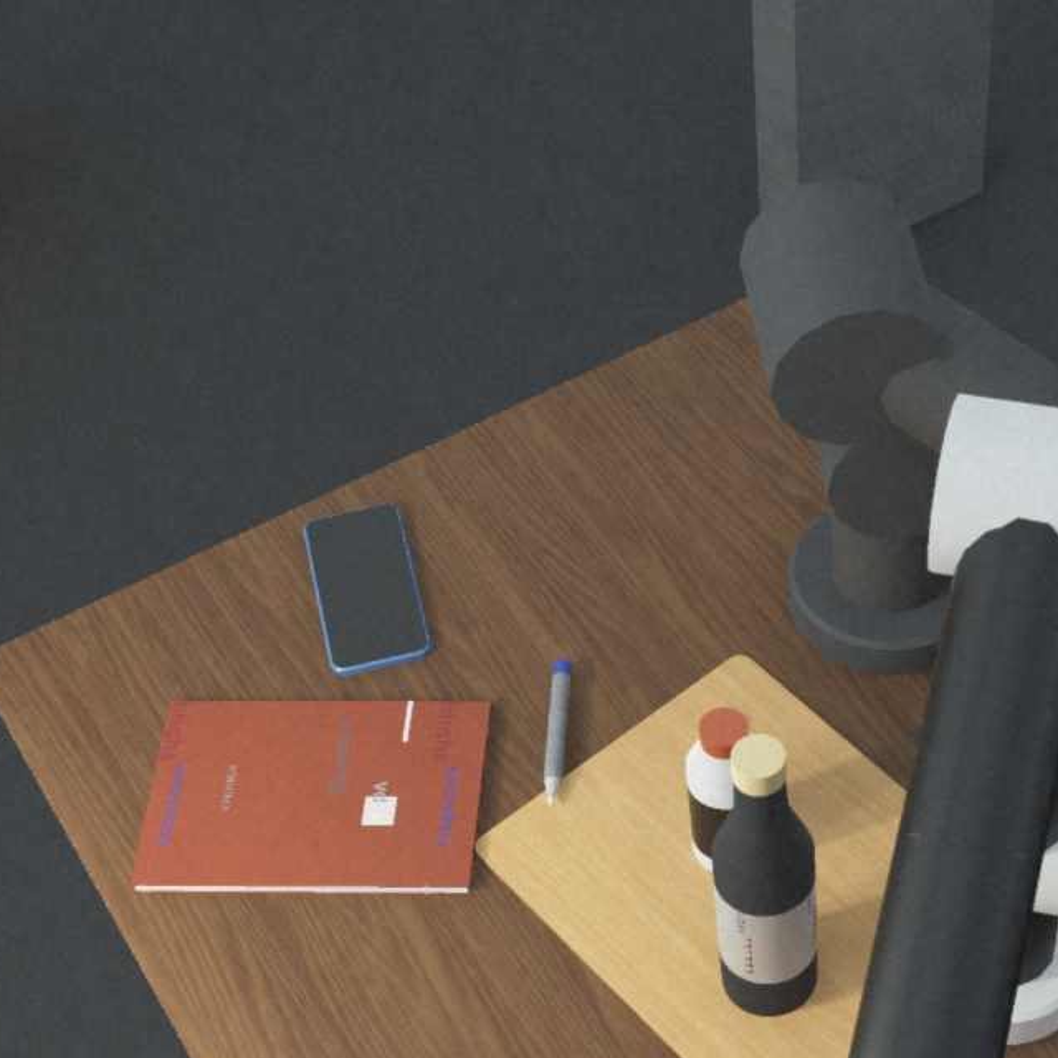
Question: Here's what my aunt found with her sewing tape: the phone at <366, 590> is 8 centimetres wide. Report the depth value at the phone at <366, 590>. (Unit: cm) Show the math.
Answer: Physical size = 8.0 cm (as stated)
Opposite edges: (317, 600), (416, 578)
Apparent size = √((416 − 317)² + (600 − 578)²) = 101 px
Focal length ≈ 2320 px
Depth = focal length × physical size ÷ apparent size = 2320 × 8.0 ÷ 101 = 183.8 cm
